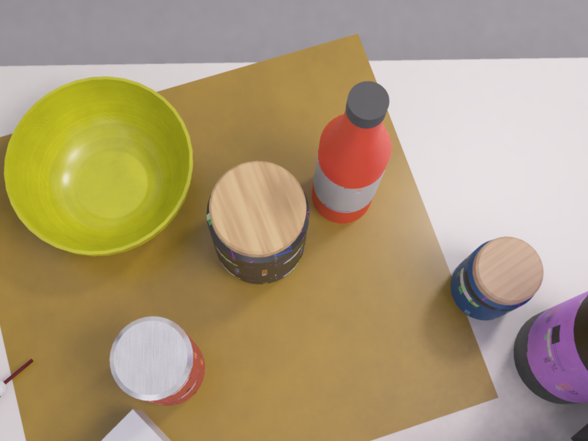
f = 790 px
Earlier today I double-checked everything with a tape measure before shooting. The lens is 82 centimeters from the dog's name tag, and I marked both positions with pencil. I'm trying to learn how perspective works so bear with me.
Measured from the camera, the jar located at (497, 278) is 67 centimeters away.
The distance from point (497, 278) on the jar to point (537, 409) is 15 centimeters.
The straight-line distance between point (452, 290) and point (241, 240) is 23 centimeters.
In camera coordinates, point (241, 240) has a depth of 65 centimeters.
